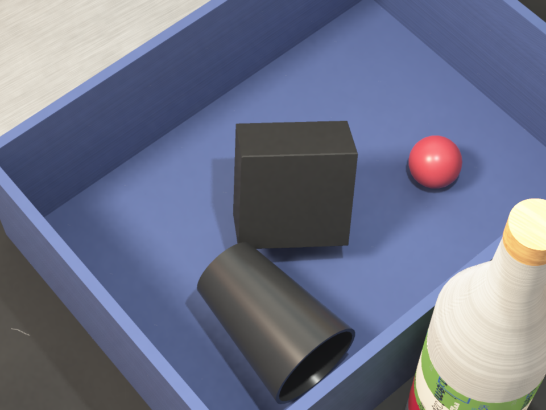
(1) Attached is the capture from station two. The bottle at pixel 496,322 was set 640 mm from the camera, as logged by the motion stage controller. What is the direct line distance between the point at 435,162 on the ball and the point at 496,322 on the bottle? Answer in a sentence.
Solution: A straight line from the point at 435,162 on the ball to the point at 496,322 on the bottle would be 288 mm long.
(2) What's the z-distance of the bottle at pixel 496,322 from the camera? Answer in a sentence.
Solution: The bottle at pixel 496,322 sits 640 mm from the camera.
